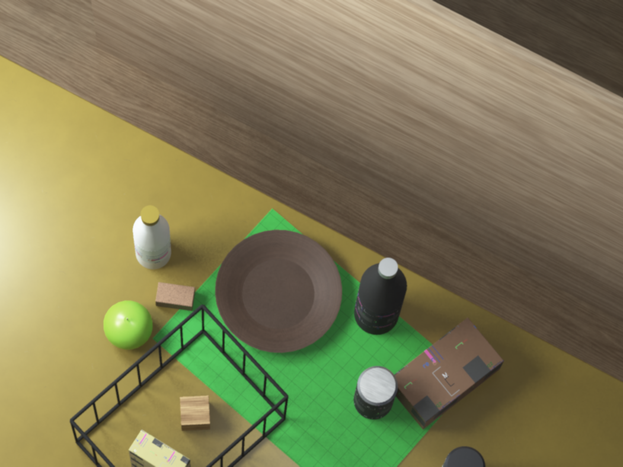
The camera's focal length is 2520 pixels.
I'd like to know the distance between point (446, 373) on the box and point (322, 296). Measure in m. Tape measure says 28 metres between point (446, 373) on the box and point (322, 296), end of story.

28 metres can't be right. It looks like about 0.25 metres.

